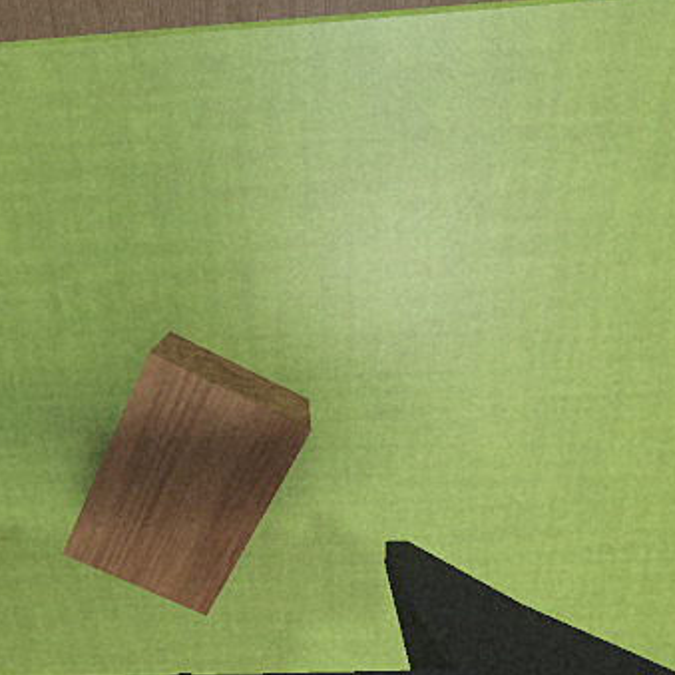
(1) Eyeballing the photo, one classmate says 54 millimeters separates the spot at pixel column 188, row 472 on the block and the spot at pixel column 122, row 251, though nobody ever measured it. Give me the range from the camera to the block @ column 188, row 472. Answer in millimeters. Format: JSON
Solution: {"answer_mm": 152}
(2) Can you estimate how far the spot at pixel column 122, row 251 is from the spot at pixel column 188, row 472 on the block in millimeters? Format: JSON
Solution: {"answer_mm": 66}
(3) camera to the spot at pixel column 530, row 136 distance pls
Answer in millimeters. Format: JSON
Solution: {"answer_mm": 168}
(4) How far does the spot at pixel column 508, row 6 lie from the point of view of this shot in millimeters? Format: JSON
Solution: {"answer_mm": 161}
